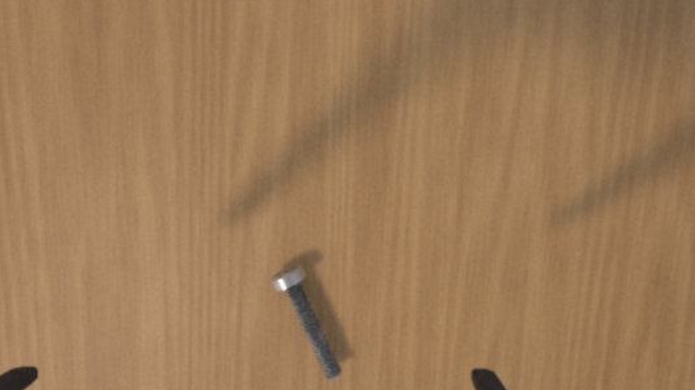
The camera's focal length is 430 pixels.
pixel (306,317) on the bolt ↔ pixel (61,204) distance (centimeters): 9.2
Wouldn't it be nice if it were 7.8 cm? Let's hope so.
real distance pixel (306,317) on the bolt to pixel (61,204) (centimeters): 9.2
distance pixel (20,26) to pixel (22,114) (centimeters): 2.8
